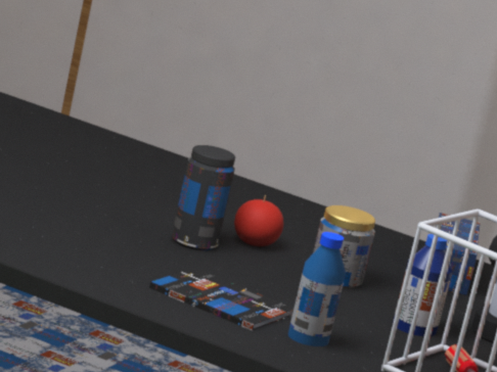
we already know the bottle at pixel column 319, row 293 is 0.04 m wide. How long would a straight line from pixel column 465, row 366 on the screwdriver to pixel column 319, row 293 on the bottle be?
I get 0.16 m.
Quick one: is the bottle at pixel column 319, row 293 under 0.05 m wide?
Yes
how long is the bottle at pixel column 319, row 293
0.11 m end to end.
